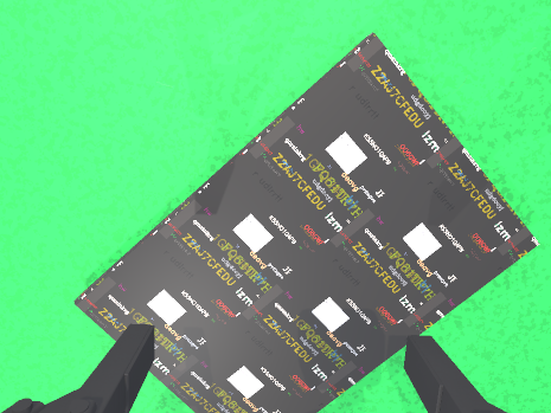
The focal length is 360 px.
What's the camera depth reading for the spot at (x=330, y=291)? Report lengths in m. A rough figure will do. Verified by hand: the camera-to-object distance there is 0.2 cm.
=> About 0.2 meters, going by the photo. Is 0.2 cm a typo?
